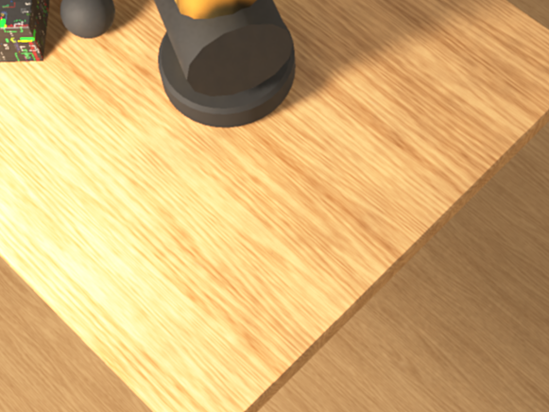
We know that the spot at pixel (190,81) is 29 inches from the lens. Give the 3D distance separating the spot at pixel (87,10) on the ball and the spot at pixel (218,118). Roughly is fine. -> 5 inches
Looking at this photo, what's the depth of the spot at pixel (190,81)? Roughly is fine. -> 29 inches
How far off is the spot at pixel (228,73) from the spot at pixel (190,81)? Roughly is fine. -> 1 inch
